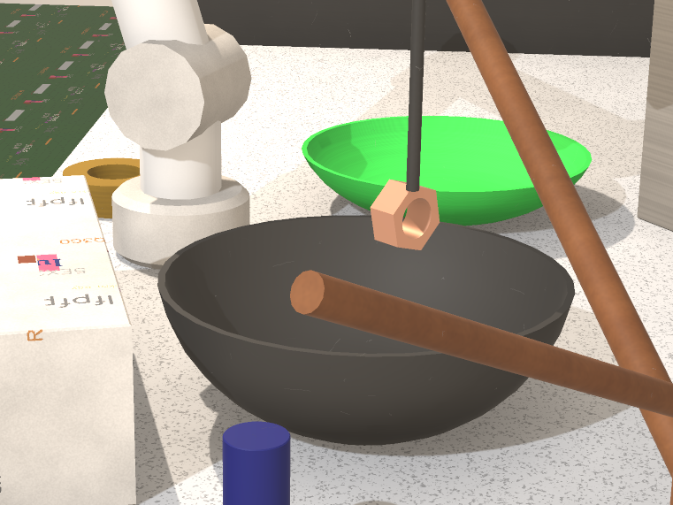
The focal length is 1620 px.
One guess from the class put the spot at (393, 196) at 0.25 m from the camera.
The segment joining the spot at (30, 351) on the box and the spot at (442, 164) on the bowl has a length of 0.481 m.
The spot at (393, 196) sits 0.411 m from the camera.
